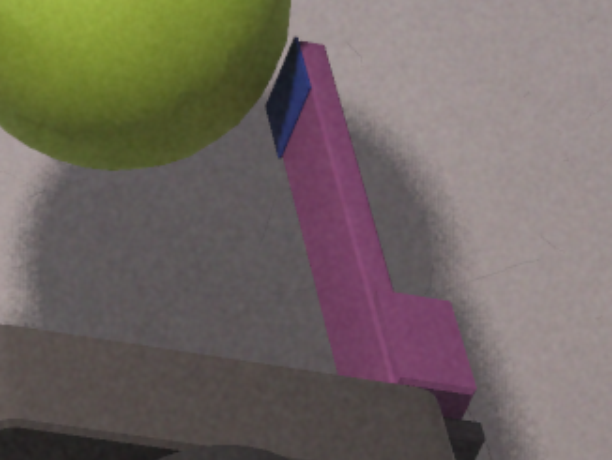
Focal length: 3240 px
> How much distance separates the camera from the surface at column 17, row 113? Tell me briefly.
About 71.9 centimeters from the camera.
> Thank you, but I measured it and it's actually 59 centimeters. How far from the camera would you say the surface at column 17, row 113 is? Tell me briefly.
From what you told me, 59 centimeters.
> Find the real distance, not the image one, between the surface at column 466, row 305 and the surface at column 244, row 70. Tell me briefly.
Straight line: 11.5 centimeters.
